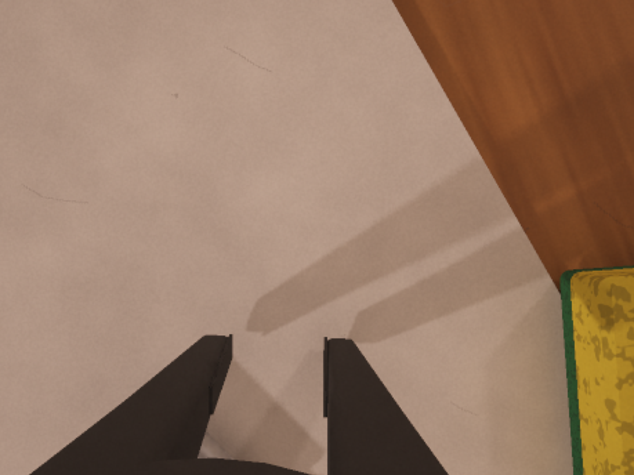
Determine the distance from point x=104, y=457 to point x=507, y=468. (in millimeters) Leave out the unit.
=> 112
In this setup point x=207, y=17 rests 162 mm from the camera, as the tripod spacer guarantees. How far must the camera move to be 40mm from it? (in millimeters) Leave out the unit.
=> 122
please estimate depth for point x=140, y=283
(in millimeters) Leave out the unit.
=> 164
